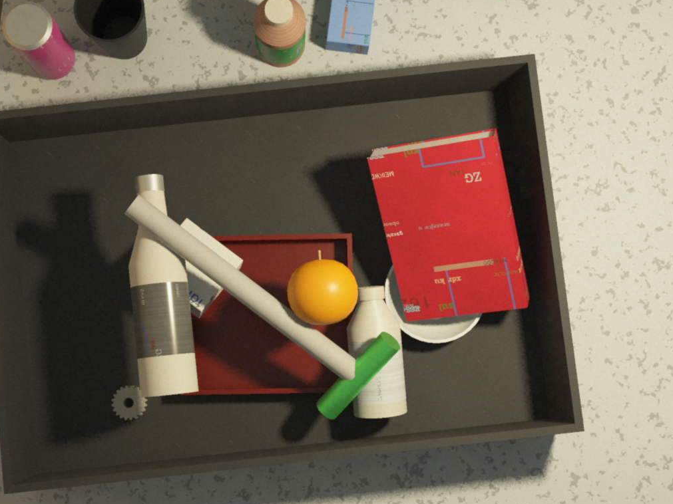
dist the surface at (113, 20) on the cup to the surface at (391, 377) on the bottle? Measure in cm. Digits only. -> 52.7
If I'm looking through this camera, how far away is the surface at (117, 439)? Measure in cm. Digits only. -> 126.9
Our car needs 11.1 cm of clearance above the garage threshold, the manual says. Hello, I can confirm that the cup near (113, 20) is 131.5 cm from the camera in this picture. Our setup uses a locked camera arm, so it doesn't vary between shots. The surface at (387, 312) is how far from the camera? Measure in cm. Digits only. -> 122.3
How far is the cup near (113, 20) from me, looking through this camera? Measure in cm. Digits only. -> 131.5
